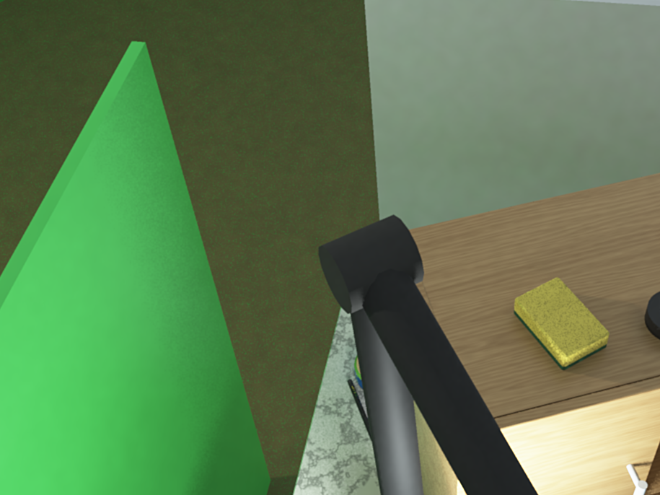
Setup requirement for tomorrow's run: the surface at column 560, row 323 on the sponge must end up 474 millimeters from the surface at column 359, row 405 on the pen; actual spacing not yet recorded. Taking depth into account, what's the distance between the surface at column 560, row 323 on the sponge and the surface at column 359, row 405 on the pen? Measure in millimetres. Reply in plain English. The distance is about 555 millimeters.
